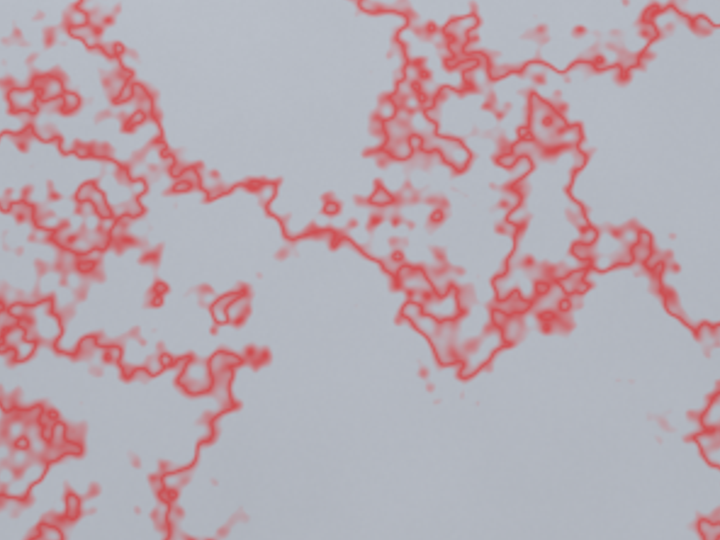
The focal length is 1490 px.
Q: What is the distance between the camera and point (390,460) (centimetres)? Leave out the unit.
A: 20.8
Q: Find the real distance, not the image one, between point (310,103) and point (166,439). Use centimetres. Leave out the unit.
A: 5.4
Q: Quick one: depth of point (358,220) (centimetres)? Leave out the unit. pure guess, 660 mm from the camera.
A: 22
